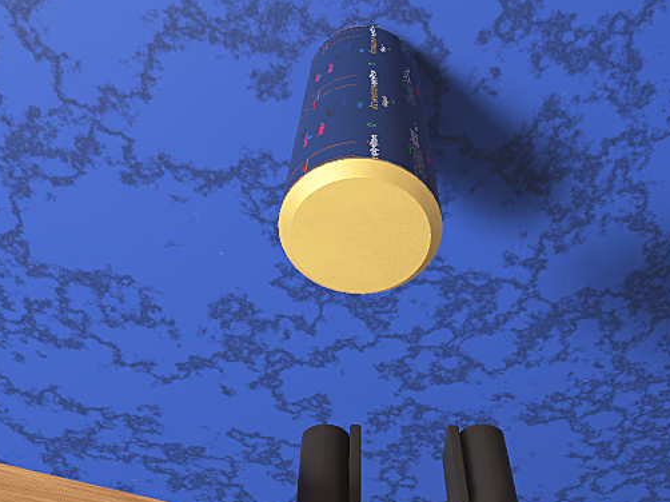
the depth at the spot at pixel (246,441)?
Approximately 19 in
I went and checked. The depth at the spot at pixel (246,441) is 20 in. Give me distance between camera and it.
20 in
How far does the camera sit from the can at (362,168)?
Approximately 7 in
